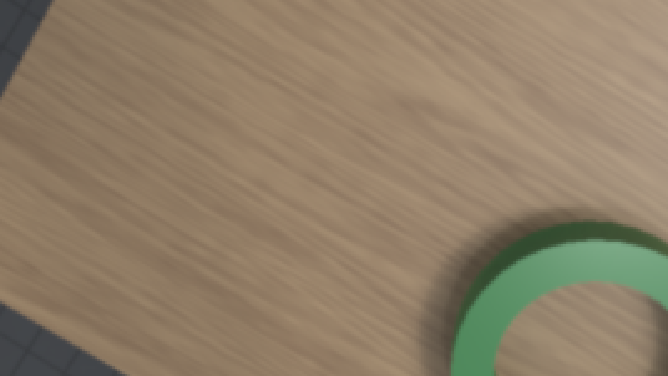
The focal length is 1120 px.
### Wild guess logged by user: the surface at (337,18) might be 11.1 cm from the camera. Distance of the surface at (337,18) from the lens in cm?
Approximately 41.9 cm

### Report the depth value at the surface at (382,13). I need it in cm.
Approximately 41.6 cm

